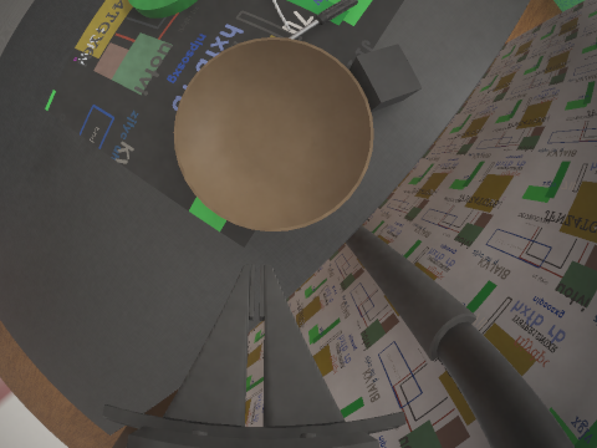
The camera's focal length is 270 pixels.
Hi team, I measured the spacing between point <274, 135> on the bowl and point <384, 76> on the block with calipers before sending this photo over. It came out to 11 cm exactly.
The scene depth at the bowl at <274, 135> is 23 cm.
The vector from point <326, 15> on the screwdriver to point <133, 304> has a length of 37.6 cm.
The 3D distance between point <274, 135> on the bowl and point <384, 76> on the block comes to 11 cm.
